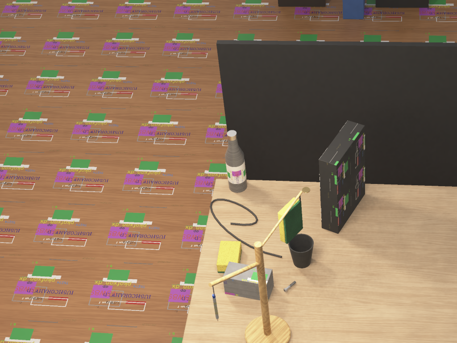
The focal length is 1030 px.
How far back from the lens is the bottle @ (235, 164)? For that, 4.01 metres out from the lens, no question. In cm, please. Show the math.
Distance from the camera = 401.0 cm (from the question)
Answer: 401.0 cm
